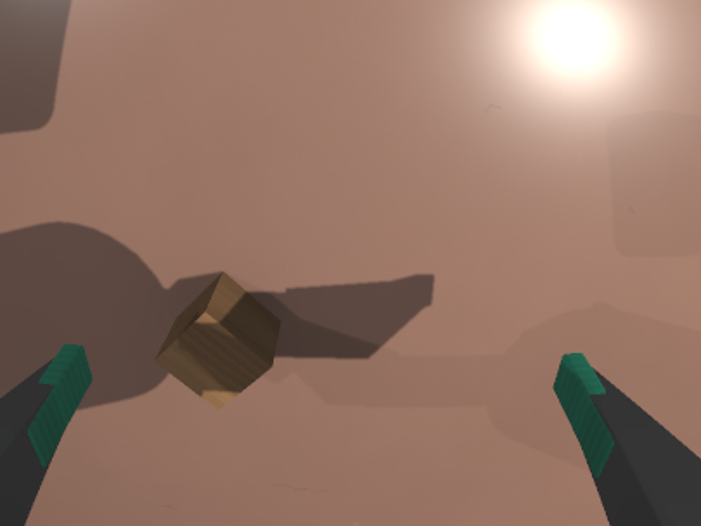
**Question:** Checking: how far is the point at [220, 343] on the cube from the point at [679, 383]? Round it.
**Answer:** approx 7 inches

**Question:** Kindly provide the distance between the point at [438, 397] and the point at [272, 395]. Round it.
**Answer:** It comes to 2 inches.

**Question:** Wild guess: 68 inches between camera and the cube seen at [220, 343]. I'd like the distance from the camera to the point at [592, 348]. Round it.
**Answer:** Somewhere near 7 inches.

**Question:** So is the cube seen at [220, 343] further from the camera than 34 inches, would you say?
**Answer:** No.

